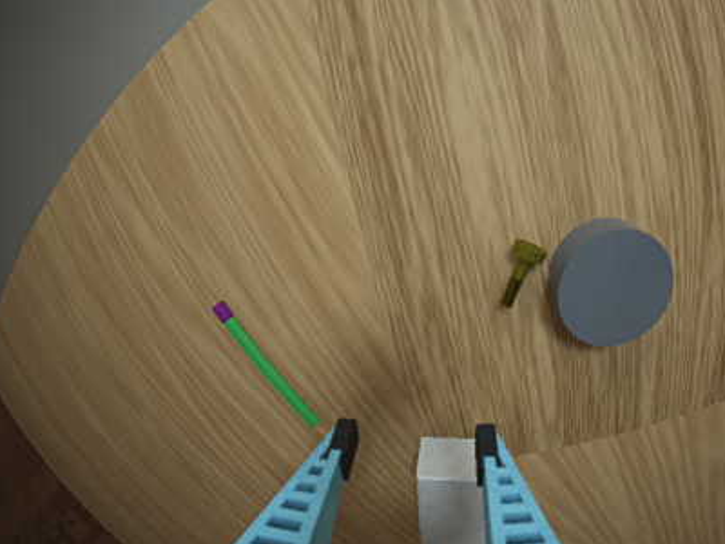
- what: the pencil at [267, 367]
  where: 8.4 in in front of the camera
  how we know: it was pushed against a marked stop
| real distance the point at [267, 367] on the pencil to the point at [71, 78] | 51.5 in |
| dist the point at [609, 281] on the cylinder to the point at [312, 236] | 5.2 in |
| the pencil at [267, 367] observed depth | 8.4 in |
